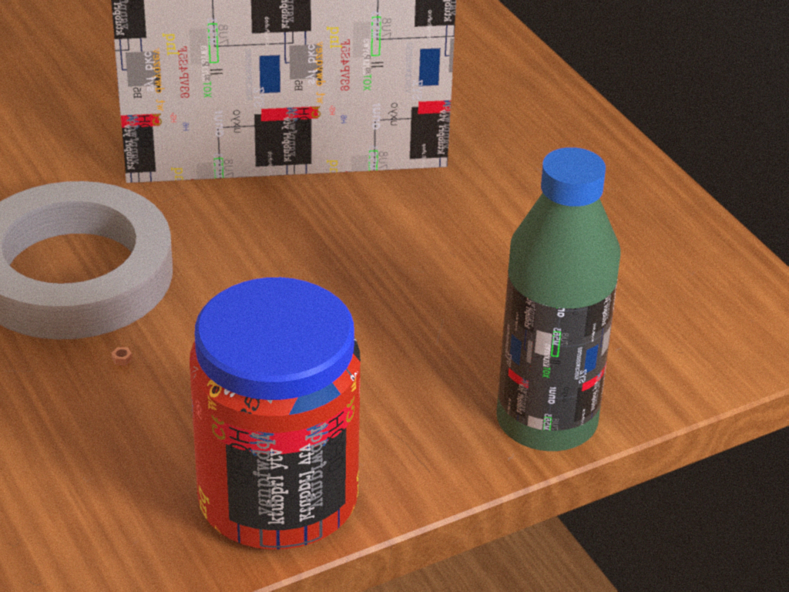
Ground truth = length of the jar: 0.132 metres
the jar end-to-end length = 0.132 metres.
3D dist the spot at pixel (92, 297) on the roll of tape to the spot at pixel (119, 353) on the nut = 0.035 metres.
